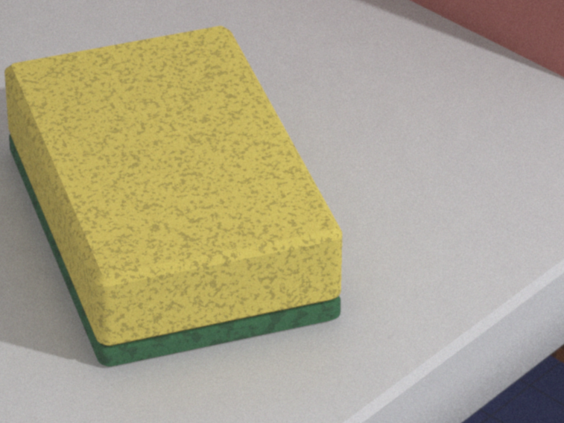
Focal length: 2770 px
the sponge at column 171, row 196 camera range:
69 cm
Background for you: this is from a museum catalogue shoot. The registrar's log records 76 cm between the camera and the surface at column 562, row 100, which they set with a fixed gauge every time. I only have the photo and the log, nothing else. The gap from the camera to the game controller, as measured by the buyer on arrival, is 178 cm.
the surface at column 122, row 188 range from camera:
68 cm
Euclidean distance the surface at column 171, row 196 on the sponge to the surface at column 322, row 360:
5 cm
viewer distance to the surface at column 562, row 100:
76 cm
